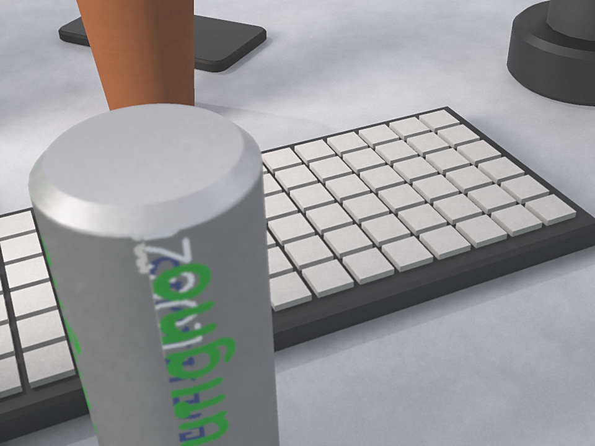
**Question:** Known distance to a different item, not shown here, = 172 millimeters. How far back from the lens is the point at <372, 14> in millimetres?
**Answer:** Depth: 599 millimeters.

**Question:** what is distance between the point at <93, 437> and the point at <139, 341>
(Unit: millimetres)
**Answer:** That's roughly 120 millimeters.

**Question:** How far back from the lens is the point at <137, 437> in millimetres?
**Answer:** 195 millimeters from the camera.

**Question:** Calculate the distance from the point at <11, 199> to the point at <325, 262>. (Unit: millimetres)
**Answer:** roughly 181 millimeters

